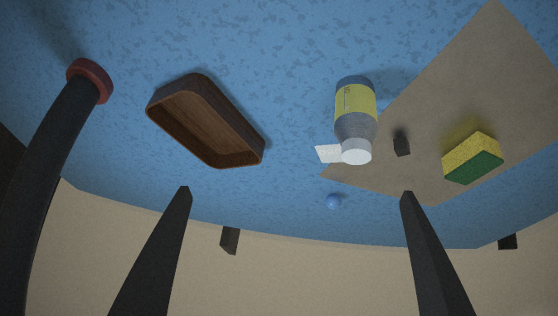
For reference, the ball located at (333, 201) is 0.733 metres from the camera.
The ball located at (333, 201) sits 0.733 metres from the camera.
